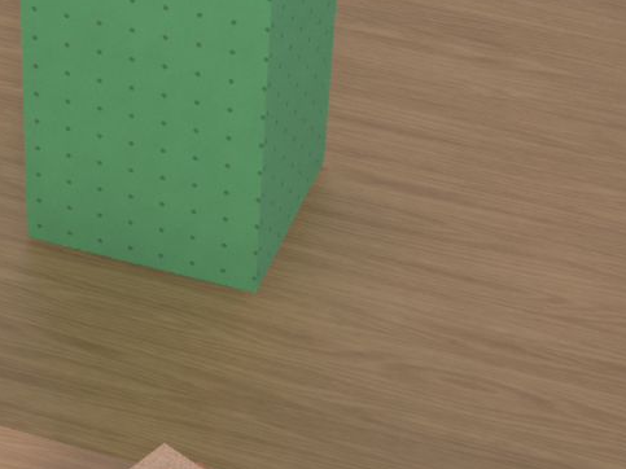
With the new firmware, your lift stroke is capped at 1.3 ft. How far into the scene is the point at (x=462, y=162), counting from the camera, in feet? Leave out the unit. 9.5
